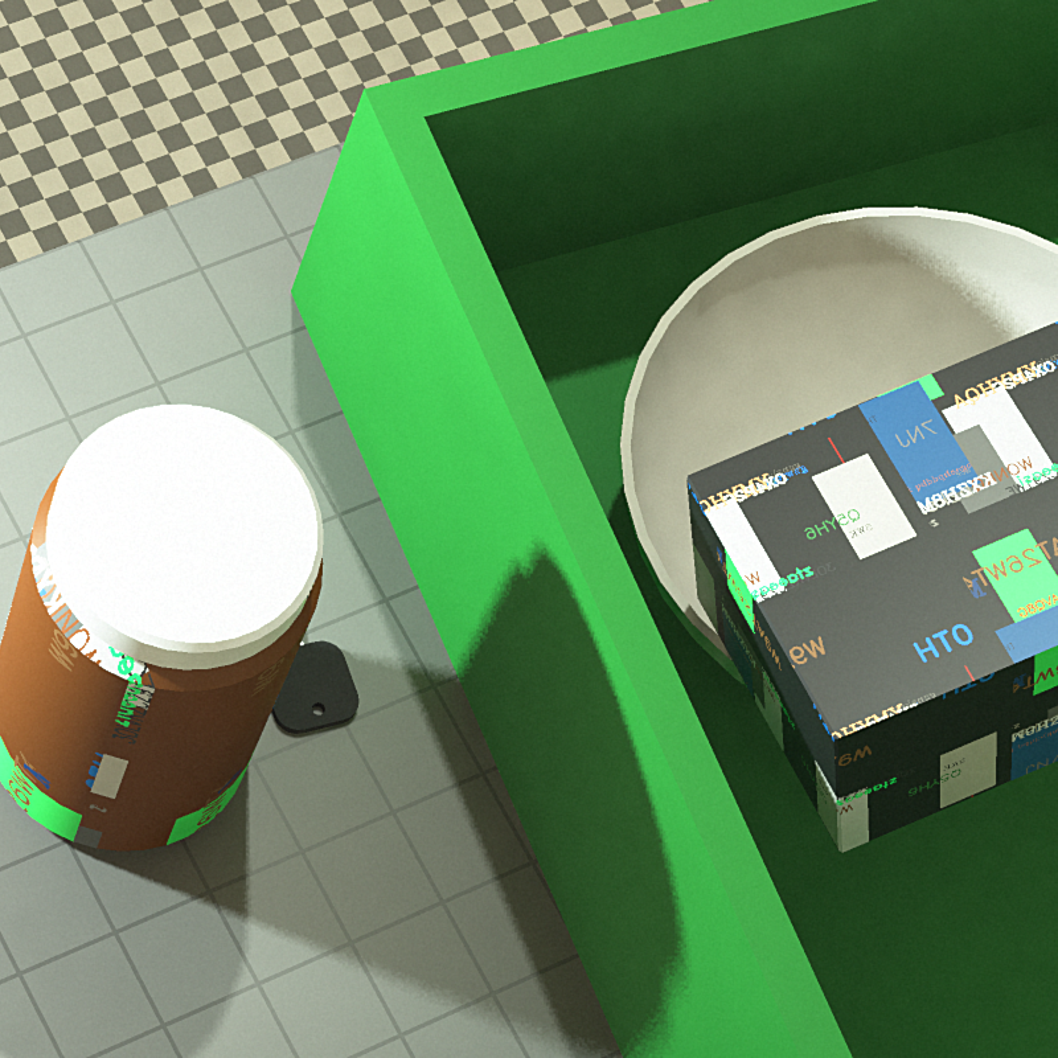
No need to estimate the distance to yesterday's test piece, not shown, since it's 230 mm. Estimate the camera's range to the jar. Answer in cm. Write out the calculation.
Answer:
Actual size ≈ 7.7 cm
Opposite edges: (16, 589), (289, 667)
Size in the image = √((289 − 16)² + (667 − 589)²) = 284 px
Focal length ≈ 4170 px
Distance = focal length × actual size / size in the image = 4170 × 7.7 / 284 = 113.1 cm
